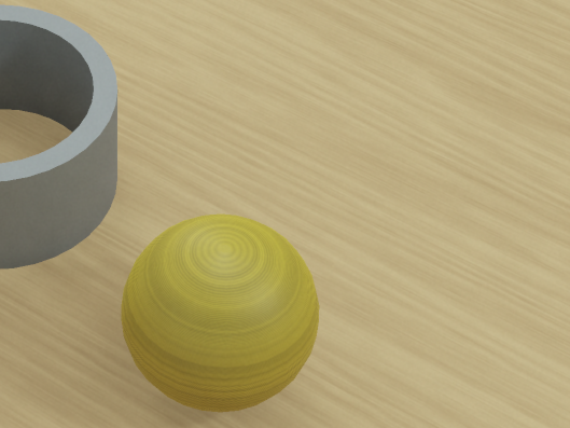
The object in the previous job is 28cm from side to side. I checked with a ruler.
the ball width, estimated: 6.4cm
